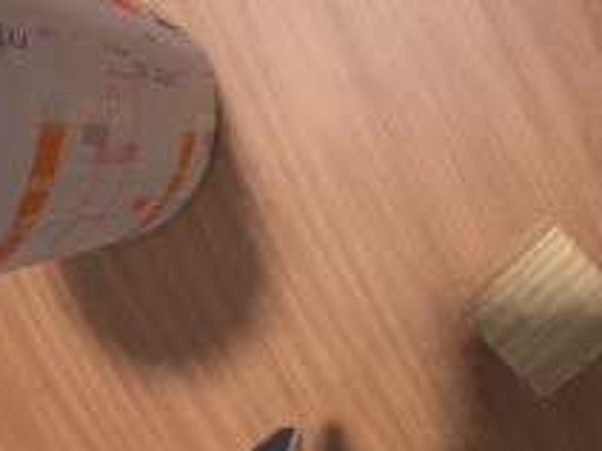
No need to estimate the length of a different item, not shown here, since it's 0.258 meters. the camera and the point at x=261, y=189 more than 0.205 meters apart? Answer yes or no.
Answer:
No.
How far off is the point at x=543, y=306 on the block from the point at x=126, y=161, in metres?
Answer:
0.091 meters.
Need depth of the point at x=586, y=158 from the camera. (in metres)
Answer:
0.155 meters.
